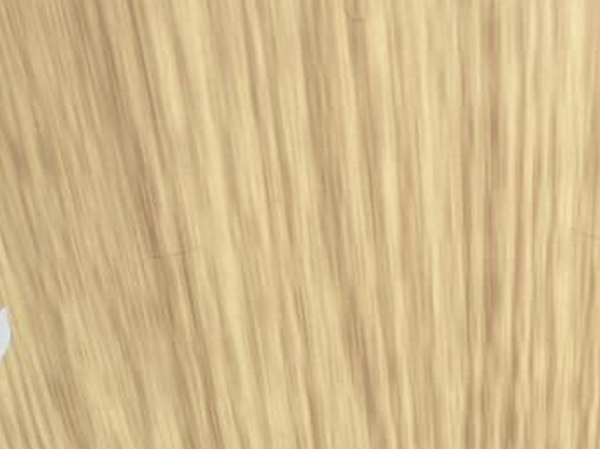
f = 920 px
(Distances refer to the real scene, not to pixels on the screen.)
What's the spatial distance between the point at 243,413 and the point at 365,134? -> 180 millimetres
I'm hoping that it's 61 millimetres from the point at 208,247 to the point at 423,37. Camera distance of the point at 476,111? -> 414 millimetres
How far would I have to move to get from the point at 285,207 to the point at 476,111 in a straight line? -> 102 millimetres
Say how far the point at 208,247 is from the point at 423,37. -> 149 millimetres
